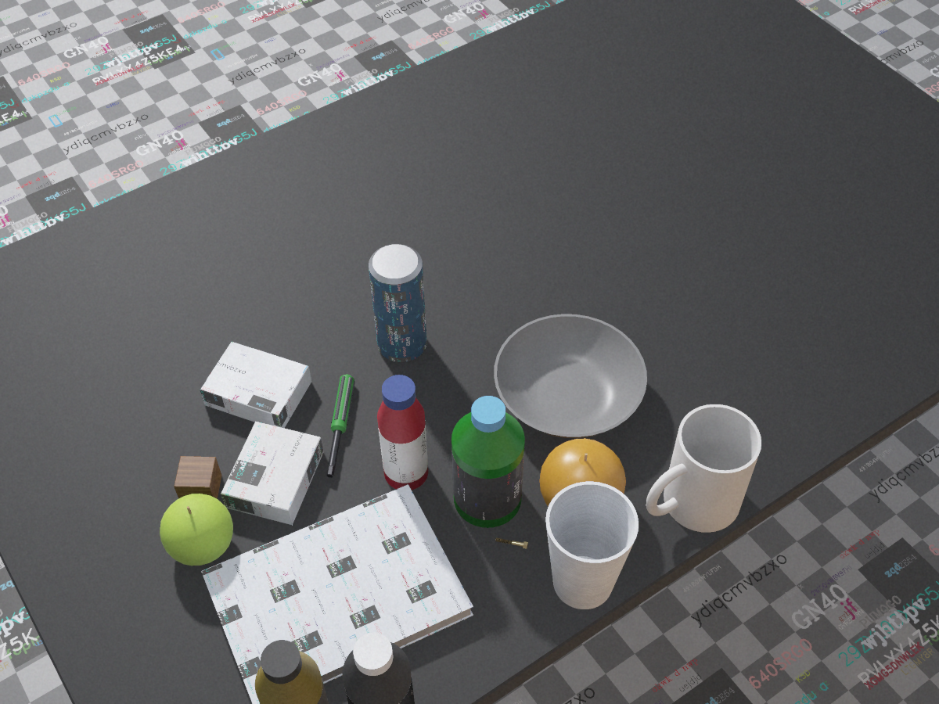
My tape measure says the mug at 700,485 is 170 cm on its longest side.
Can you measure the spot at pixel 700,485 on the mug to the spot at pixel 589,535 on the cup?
11.1 cm
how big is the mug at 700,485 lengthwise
It looks closer to 12.4 cm, so I'd double-check that 170 cm.
